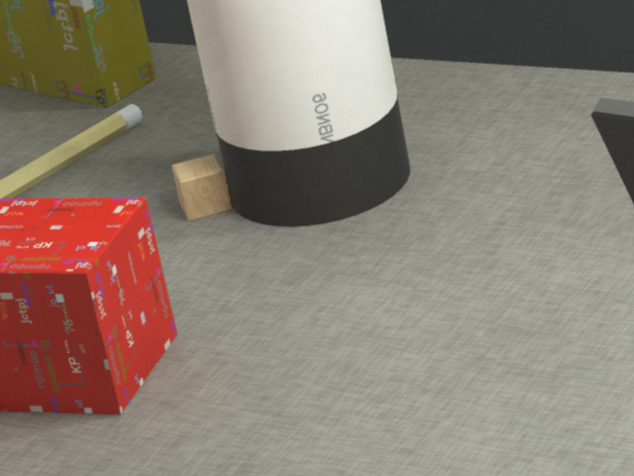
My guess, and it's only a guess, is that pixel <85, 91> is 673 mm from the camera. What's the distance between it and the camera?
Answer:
Looks like 1428 mm.
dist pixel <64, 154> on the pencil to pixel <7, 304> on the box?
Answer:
It comes to 250 mm.
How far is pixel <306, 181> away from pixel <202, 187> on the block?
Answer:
About 59 mm, straight-line.
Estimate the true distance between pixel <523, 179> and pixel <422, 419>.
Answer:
Roughly 209 mm.
